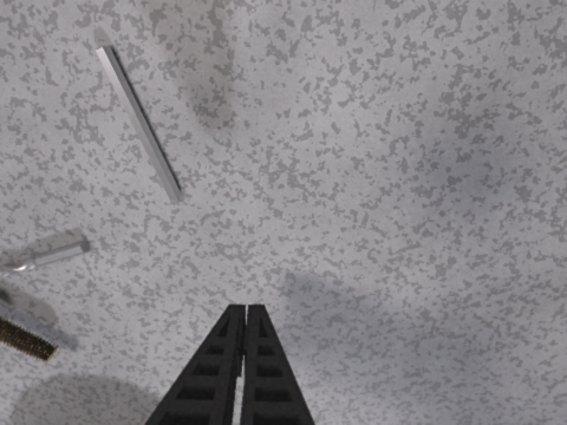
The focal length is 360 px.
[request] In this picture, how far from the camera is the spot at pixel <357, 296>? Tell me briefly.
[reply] Depth: 203 millimetres.
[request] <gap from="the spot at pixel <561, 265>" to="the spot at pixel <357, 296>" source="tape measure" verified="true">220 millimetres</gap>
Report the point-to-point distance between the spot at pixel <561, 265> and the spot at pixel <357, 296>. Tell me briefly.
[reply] It comes to 220 millimetres.
